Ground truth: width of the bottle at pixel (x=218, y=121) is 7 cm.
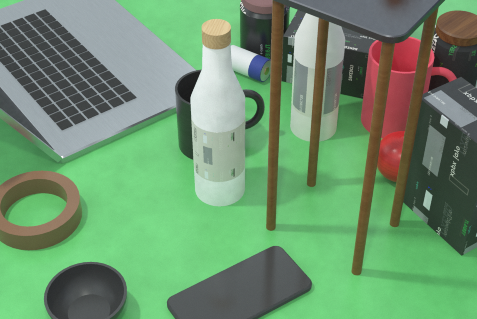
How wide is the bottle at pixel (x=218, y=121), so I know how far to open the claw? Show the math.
Actual size ≈ 7.0 cm (your figure)
No estimate is needed, so the answer is 7.0 cm.
